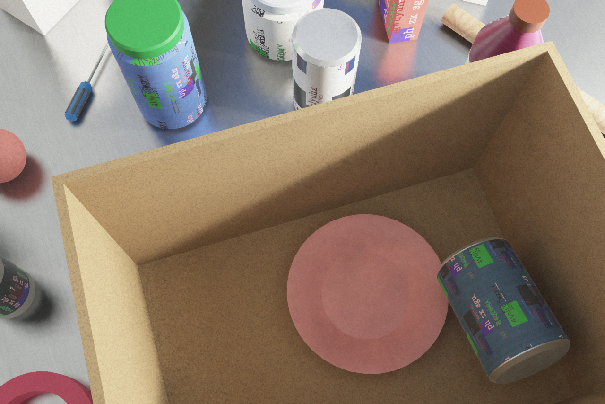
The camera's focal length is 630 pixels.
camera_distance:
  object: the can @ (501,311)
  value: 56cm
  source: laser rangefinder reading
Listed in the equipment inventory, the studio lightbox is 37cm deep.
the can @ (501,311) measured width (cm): 8
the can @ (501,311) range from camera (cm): 56
